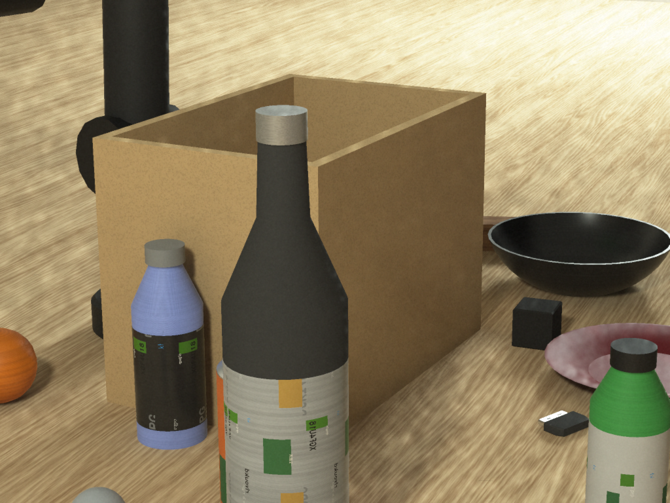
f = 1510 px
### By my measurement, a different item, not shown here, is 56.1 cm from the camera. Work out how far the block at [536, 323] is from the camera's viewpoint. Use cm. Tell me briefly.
133.2 cm from the camera.

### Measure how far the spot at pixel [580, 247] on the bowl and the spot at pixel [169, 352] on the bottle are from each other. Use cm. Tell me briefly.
My estimate is 59.4 cm.

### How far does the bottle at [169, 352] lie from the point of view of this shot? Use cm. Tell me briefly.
The camera is 112 cm from the bottle at [169, 352].

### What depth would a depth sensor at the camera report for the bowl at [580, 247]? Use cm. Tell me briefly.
It's 157.2 cm away.

